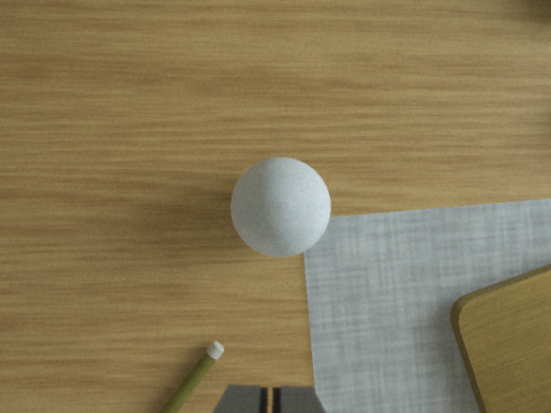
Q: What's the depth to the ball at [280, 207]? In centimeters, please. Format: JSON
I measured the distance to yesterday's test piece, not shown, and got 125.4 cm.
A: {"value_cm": 26.8}
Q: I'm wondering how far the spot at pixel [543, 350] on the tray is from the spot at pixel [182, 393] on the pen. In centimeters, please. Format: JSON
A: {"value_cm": 27.3}
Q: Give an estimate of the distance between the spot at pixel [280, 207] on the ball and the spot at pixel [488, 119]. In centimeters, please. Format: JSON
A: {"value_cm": 19.2}
